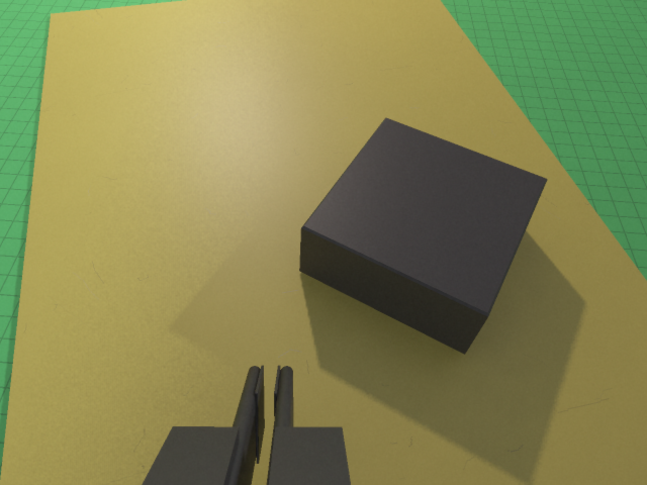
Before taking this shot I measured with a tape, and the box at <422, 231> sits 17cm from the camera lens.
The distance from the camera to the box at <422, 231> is 17cm.
